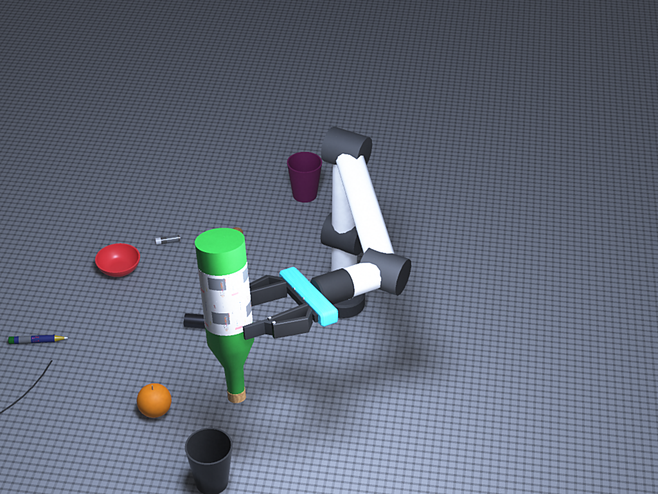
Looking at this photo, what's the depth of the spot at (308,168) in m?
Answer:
2.66 m
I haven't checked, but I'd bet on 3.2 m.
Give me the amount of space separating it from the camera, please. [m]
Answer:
2.66 m
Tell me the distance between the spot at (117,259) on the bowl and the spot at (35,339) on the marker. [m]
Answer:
0.27 m
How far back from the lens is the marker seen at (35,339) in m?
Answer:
2.32 m
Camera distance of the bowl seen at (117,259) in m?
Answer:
2.5 m
